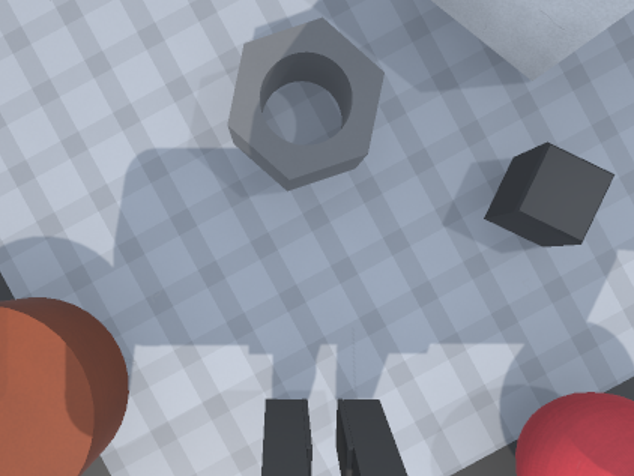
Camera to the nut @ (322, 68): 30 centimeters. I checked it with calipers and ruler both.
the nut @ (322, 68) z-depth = 30 centimeters
